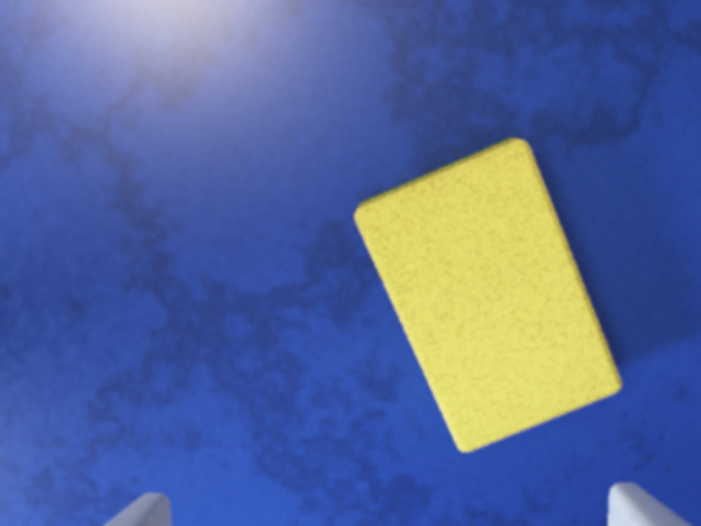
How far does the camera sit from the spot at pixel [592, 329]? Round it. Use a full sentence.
The z-distance from the camera to the spot at pixel [592, 329] is 10 in.
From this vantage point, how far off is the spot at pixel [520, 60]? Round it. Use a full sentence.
The distance from the camera to the spot at pixel [520, 60] is 10 in.
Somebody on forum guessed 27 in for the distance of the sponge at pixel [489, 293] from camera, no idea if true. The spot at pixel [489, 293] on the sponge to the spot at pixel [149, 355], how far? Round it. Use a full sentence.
A straight line from the spot at pixel [489, 293] on the sponge to the spot at pixel [149, 355] would be 5 in long.
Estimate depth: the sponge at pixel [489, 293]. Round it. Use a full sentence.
The z-distance from the camera to the sponge at pixel [489, 293] is 10 in.
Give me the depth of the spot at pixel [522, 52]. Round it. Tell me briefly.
The spot at pixel [522, 52] sits 10 in from the camera.
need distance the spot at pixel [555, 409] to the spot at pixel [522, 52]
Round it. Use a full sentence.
The direct distance between the spot at pixel [555, 409] and the spot at pixel [522, 52] works out to 5 in.
